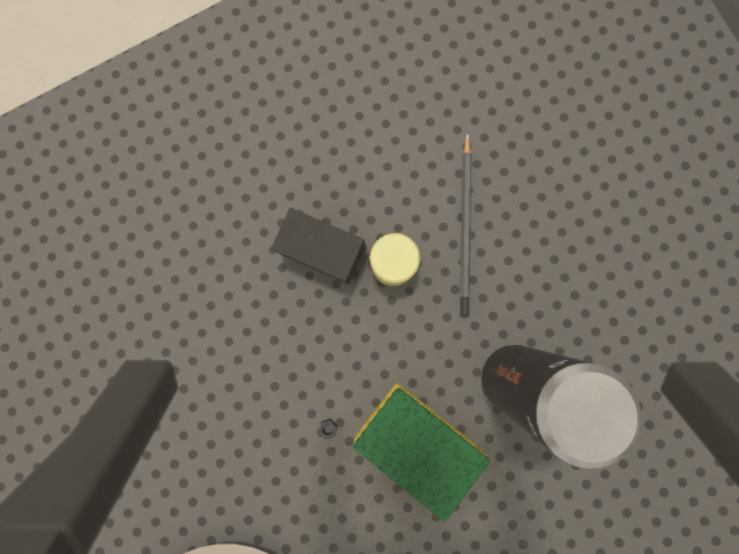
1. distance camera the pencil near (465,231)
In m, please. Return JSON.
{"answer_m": 0.364}
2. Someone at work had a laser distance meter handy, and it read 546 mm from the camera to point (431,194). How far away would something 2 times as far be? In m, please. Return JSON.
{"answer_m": 1.092}
